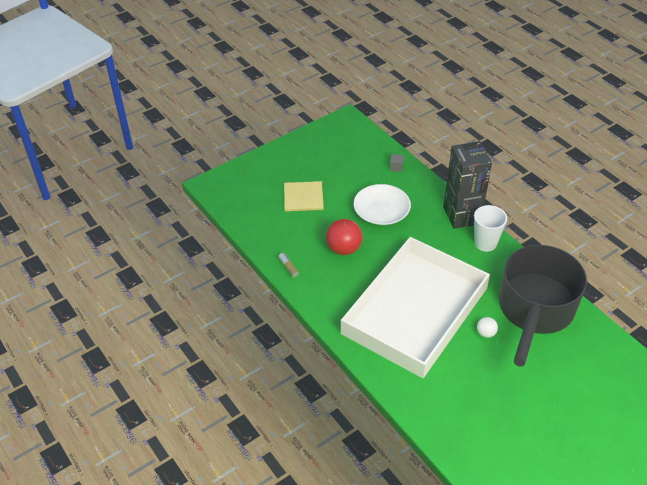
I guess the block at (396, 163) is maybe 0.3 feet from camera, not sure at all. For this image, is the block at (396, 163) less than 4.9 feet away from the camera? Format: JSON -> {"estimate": false}
